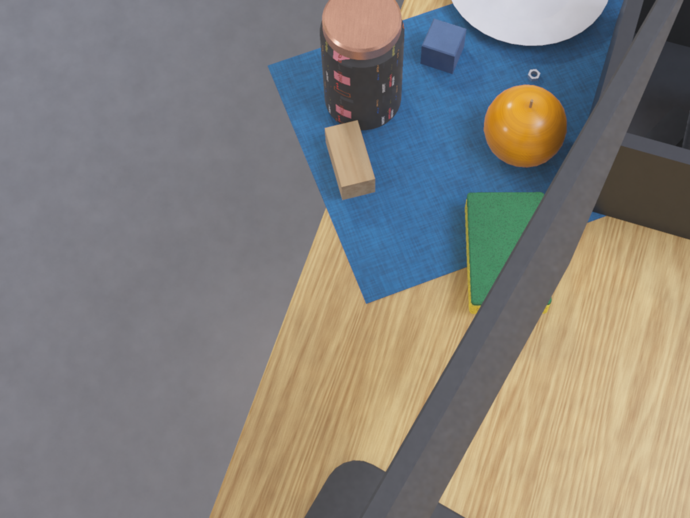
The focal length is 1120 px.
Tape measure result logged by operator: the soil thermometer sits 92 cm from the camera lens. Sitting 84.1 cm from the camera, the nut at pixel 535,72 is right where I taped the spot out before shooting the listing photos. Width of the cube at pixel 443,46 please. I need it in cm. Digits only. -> 2.9
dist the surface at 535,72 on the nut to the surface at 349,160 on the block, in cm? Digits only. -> 16.3
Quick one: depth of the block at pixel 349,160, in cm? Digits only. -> 79.4
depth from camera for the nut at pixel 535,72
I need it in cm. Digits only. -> 84.1
